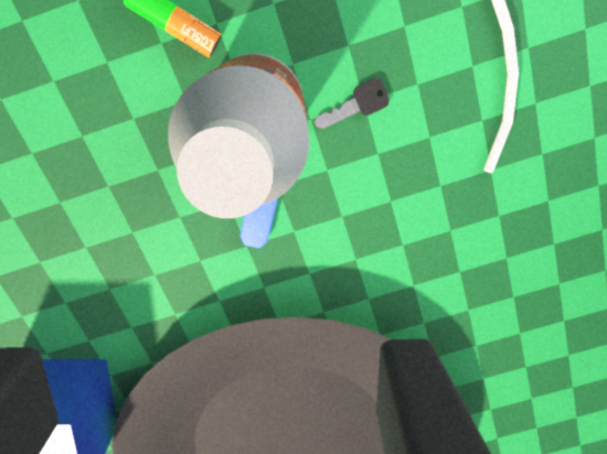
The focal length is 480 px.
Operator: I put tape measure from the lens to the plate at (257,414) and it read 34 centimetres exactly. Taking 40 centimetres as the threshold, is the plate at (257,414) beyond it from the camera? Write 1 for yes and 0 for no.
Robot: 0
